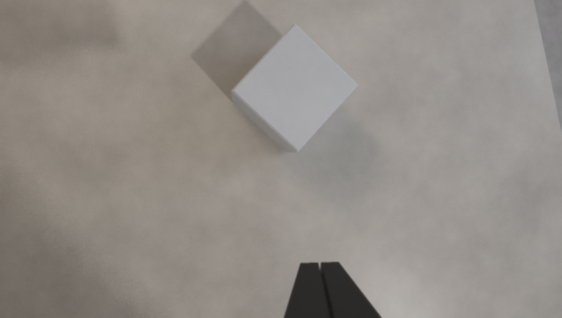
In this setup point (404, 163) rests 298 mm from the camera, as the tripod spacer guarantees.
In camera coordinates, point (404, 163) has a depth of 298 mm.
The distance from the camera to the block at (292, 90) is 229 mm.
